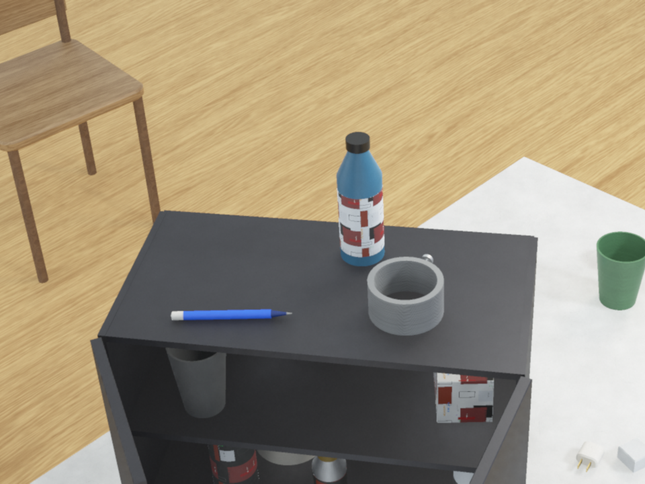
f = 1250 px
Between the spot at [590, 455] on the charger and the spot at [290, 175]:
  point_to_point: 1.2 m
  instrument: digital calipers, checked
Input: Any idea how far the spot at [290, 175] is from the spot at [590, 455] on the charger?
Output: 1.2 m
